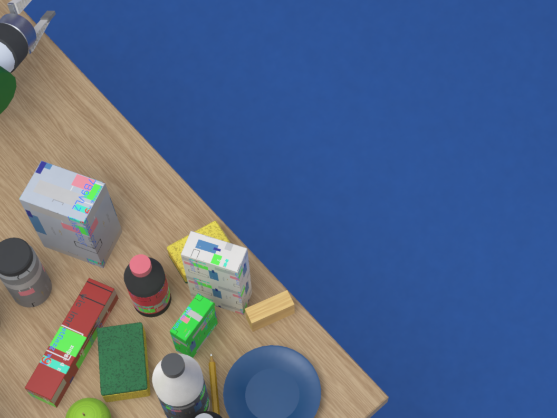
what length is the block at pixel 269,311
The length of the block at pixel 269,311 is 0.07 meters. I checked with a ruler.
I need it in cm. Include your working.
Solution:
True size = 7.0 cm, as given
There's nothing to calculate: the length is 7.0 cm.
